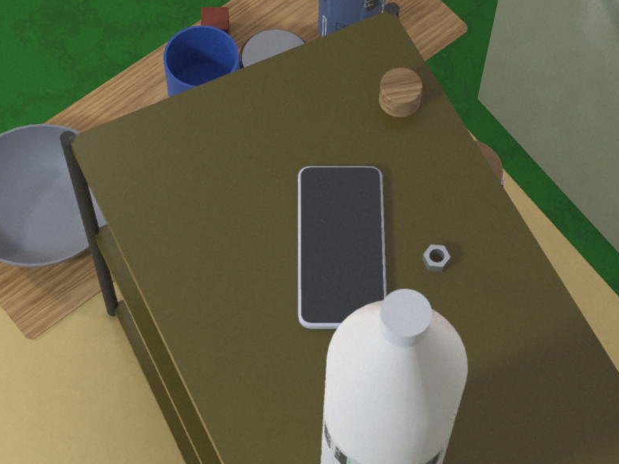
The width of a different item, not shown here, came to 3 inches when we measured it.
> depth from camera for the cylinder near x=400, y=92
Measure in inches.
49 inches
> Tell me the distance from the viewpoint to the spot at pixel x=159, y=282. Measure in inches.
47 inches
